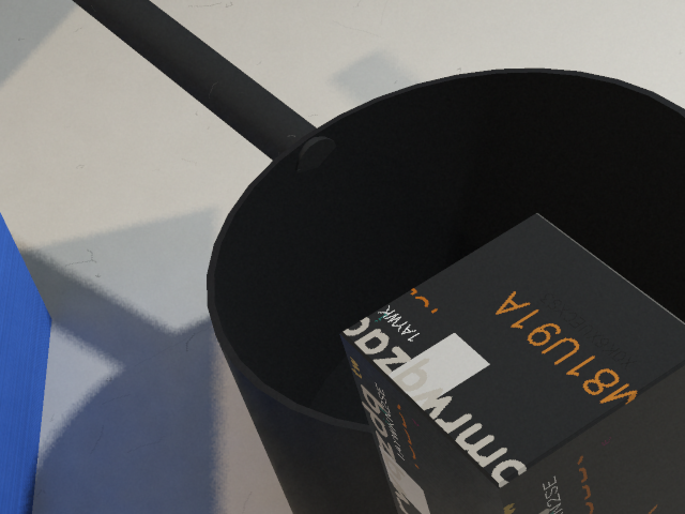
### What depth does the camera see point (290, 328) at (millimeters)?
692mm

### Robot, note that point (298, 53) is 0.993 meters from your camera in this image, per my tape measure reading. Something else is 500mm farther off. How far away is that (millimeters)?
1493mm

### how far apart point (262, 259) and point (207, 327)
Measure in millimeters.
125mm

